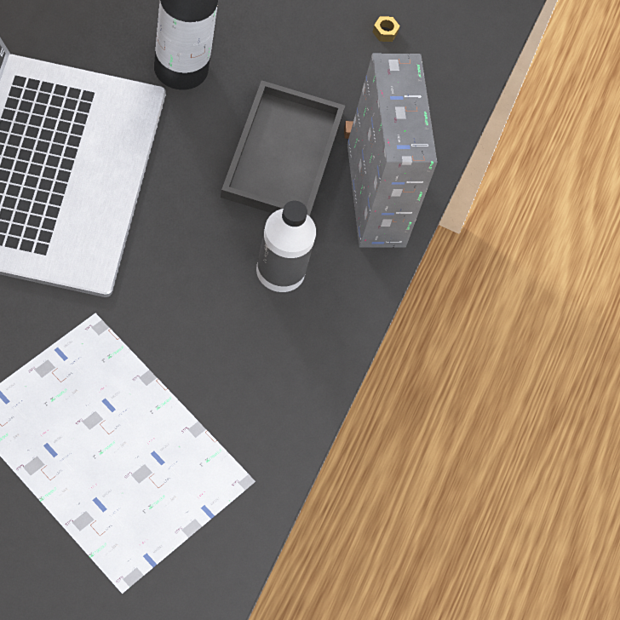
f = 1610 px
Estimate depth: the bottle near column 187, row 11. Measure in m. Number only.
2.08

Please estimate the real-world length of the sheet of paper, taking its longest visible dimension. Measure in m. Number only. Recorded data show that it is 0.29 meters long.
0.29

